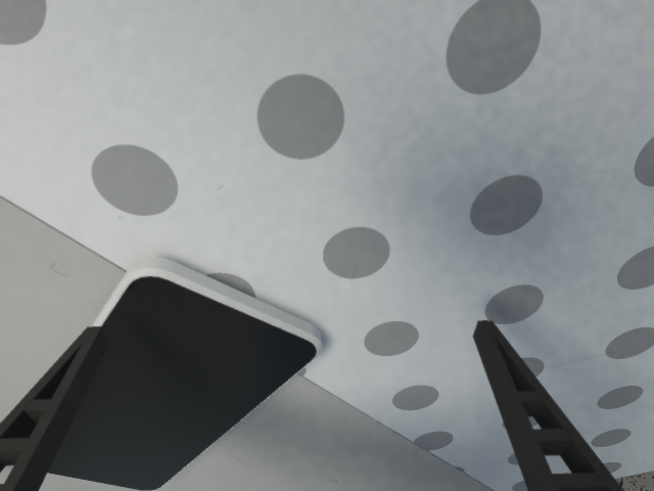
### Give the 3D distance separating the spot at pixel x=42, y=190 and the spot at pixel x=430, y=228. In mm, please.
Somewhere around 114 mm.

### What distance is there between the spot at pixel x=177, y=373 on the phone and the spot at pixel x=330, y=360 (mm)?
They're about 61 mm apart.

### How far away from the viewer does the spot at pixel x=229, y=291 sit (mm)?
135 mm or so.

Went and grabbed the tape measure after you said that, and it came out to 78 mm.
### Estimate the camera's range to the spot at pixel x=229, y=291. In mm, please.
The answer is 78 mm.

